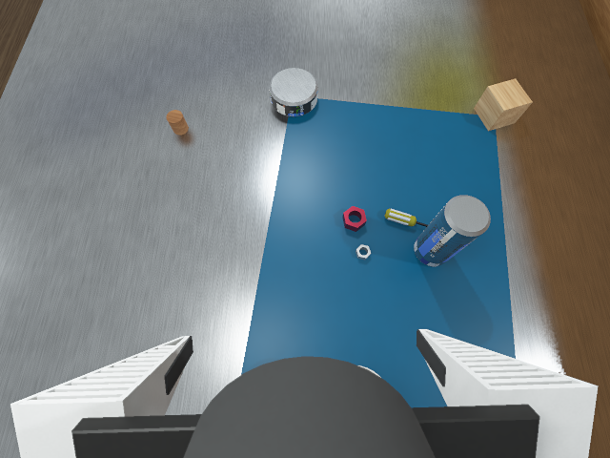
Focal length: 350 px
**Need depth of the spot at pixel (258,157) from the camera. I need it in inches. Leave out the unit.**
23.4

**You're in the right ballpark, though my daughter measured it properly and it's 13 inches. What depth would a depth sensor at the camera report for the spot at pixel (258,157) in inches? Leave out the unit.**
13

